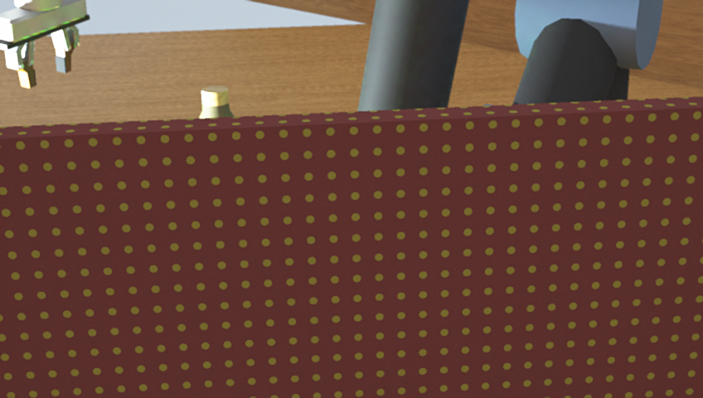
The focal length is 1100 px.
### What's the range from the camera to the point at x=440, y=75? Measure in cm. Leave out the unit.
97.7

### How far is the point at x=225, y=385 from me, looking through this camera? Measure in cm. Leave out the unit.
62.3

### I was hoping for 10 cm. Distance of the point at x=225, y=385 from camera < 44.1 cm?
No

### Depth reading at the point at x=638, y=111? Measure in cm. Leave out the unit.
58.1

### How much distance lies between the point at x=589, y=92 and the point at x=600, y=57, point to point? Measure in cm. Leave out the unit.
3.1

